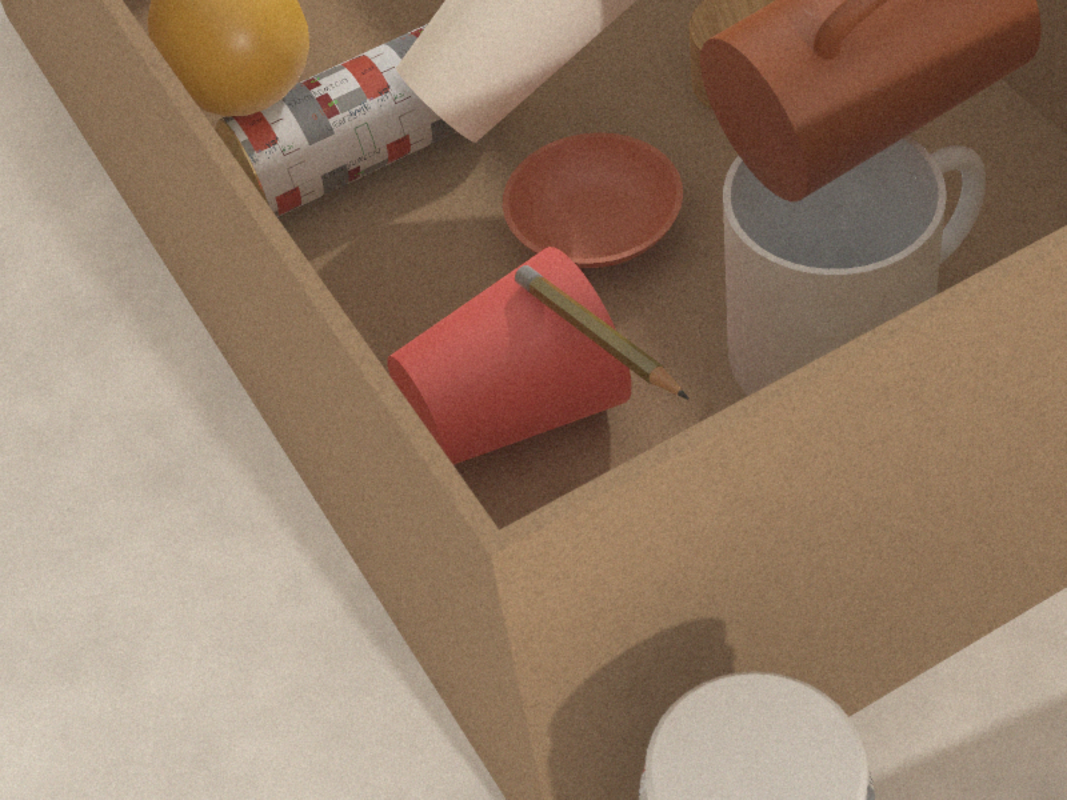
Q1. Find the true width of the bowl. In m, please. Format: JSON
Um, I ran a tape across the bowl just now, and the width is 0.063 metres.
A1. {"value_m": 0.063}

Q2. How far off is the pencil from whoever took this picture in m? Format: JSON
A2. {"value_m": 0.56}

